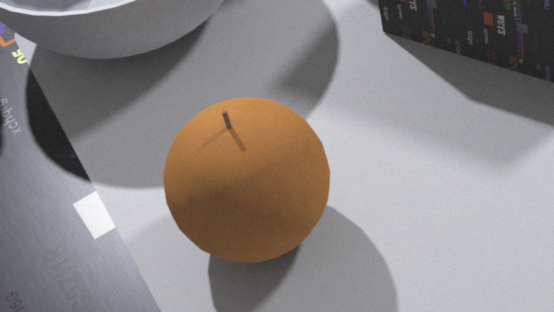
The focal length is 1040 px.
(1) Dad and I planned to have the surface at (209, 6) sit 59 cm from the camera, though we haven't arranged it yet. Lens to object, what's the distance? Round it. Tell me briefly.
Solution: The depth is 58 cm.
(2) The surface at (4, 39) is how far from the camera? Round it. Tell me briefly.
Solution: It's about 66 cm away.
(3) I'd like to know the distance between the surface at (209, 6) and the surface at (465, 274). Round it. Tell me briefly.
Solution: Around 21 cm.
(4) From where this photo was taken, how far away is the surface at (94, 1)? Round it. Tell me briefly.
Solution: Depth: 66 cm.
